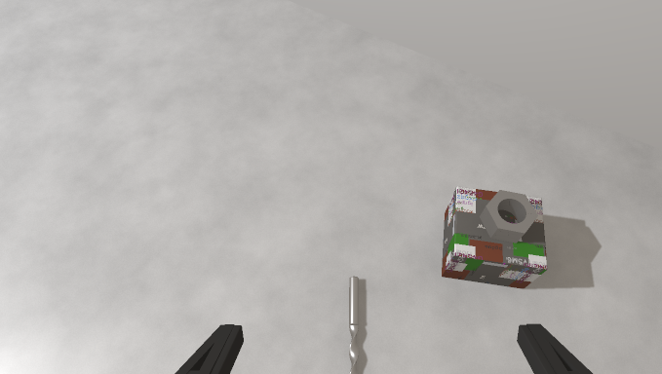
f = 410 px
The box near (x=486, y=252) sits 28 cm from the camera.
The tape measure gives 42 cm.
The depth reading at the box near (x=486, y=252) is 42 cm.
